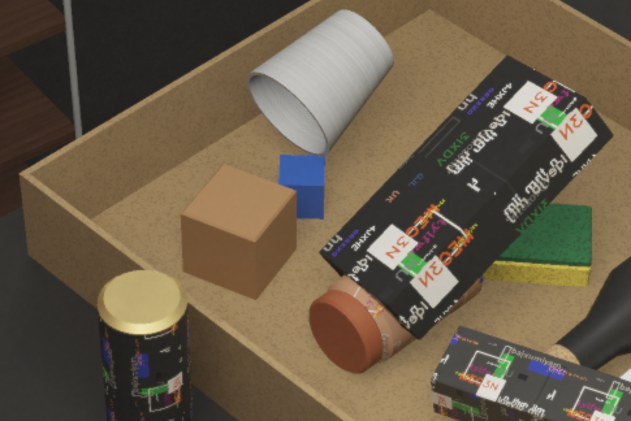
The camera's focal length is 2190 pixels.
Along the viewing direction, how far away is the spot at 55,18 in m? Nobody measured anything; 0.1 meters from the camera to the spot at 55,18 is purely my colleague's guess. about 2.35 meters
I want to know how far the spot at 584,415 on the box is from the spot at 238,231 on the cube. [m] about 0.27 meters
